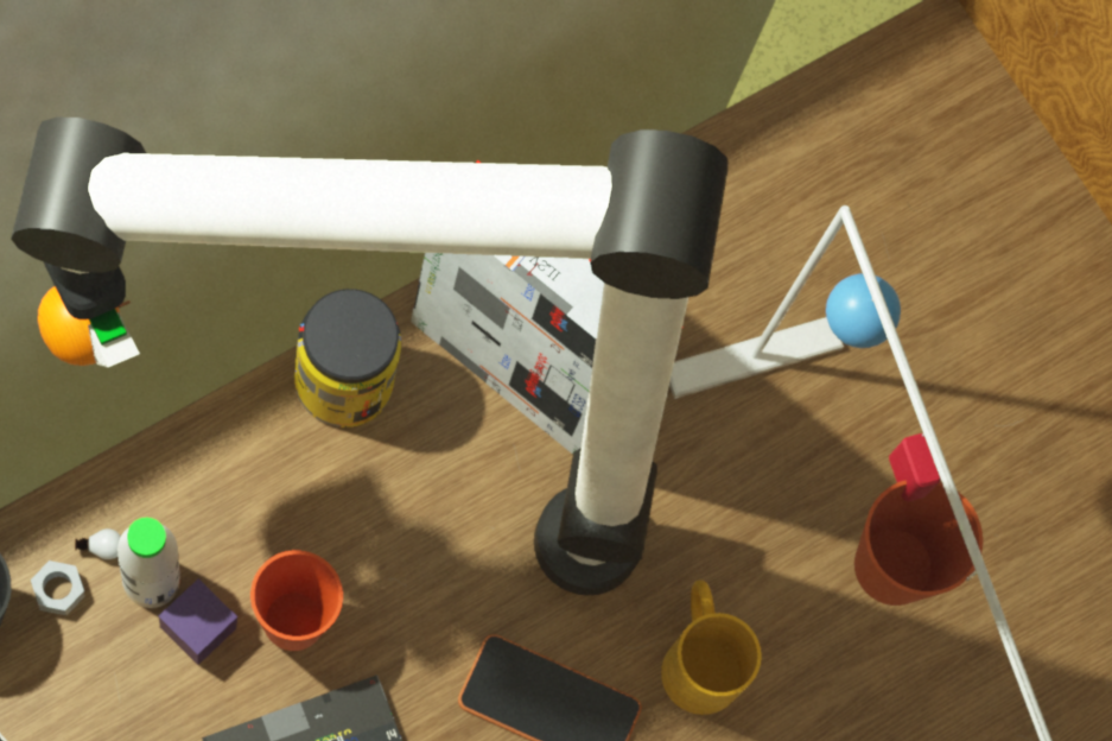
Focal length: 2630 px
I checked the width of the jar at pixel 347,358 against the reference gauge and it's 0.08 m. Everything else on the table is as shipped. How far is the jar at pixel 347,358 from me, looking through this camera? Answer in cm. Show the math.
True span = 8.0 cm (your figure)
Edge pixels: (297, 348), (397, 368)
Apparent span = √((397 - 297)² + (368 - 348)²) = 102 px
Depth = focal length × true span / apparent span = 2630 × 8.0 / 102 = 206.3 cm
